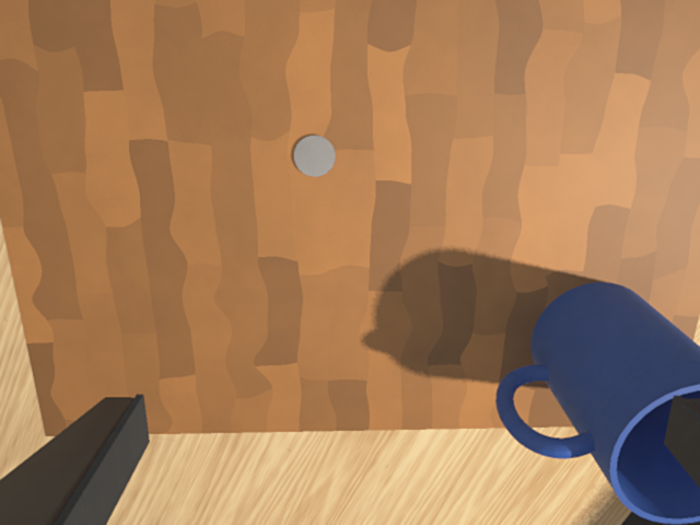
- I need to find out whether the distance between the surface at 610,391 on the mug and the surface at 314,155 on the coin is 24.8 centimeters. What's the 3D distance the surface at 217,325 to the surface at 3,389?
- 14.3 centimeters
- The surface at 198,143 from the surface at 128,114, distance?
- 3.9 centimeters
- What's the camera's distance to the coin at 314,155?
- 33.2 centimeters
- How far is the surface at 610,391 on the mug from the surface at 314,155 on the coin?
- 19.2 centimeters
